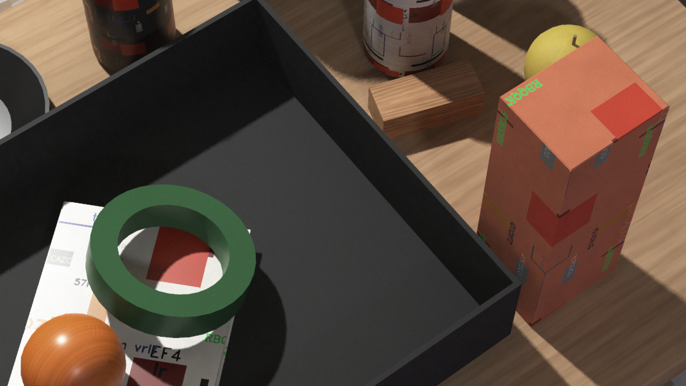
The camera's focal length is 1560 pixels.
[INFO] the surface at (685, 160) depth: 116.1 centimeters
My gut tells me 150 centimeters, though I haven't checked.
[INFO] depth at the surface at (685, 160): 116.1 centimeters
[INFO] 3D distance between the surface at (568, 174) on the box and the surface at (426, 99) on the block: 25.4 centimeters
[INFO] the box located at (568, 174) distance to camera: 91.6 centimeters
